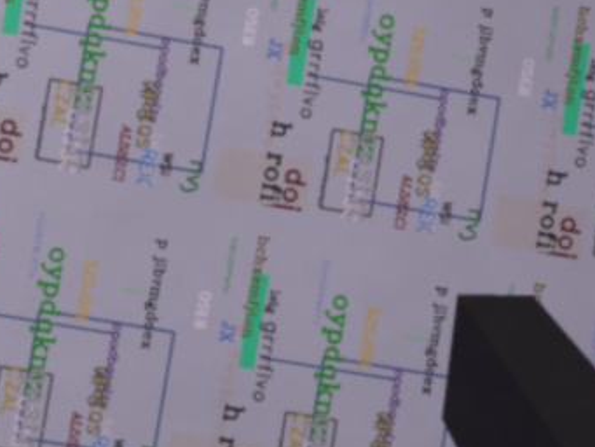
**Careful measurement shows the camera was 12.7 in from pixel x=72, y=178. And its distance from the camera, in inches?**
12.7 in

